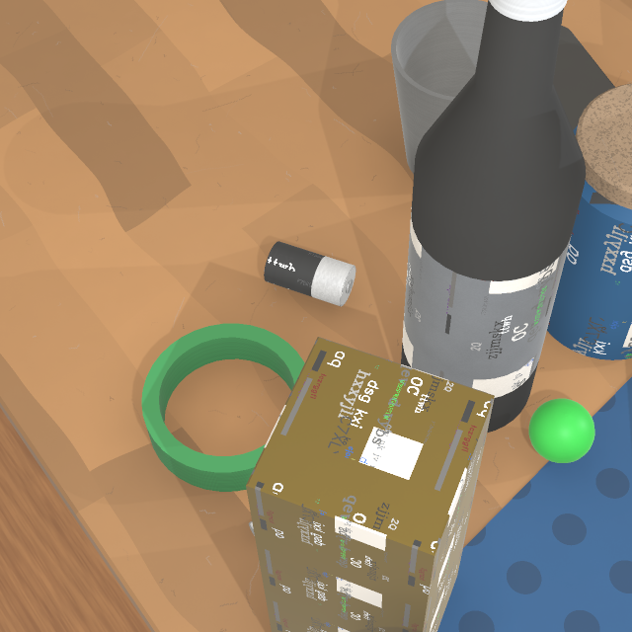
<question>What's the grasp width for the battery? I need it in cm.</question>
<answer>2.5 cm</answer>
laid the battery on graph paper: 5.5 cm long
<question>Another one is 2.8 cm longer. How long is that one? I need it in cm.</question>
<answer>8.3 cm</answer>
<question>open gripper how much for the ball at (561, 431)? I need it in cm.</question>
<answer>3.5 cm</answer>
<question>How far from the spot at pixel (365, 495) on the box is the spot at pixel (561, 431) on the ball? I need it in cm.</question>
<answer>22.6 cm</answer>
